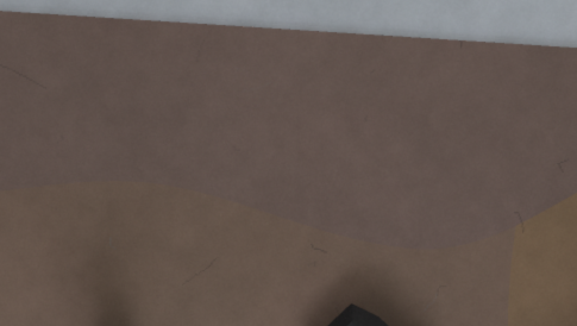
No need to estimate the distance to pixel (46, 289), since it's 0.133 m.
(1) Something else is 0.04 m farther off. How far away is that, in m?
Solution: 0.173 m
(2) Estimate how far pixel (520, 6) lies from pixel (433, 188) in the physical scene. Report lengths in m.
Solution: 0.038 m
